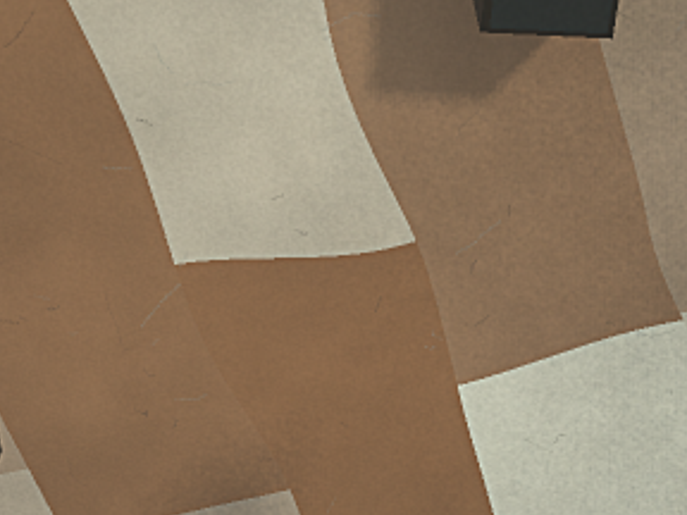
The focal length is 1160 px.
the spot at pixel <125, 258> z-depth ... 22.7 centimetres
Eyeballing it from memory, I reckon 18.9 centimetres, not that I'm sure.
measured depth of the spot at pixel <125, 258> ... 22.7 centimetres
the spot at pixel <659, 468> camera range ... 25.2 centimetres
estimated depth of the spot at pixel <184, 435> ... 25 centimetres
